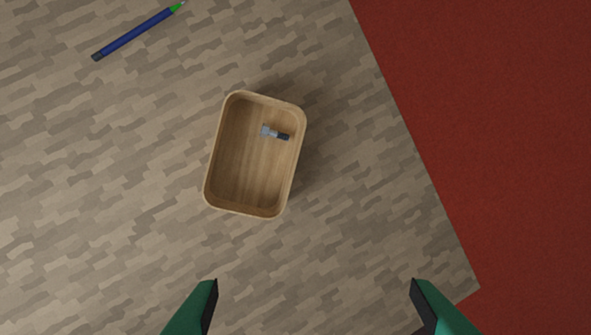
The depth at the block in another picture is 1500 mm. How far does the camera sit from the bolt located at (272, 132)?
361 mm
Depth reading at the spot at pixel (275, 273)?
392 mm
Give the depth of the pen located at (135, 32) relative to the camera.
334 mm
